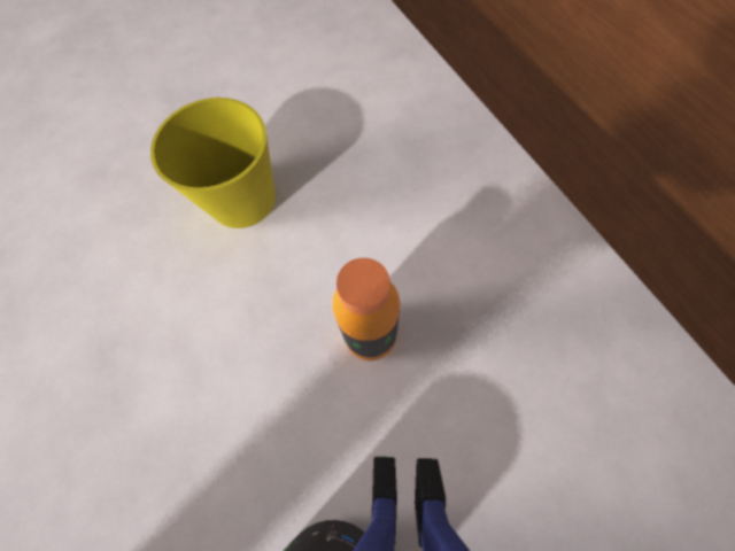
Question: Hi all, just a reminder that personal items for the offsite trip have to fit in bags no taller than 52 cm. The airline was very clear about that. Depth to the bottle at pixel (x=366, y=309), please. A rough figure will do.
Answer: That's 22 cm.

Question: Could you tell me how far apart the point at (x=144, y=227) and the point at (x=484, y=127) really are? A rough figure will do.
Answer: About 34 cm, straight-line.

